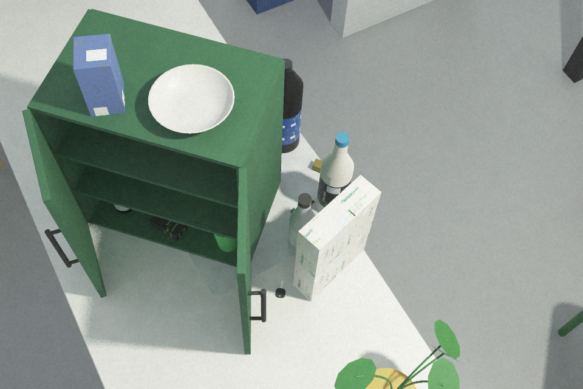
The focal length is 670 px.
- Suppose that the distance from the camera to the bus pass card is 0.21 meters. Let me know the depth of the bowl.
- Estimated at 1.28 meters.
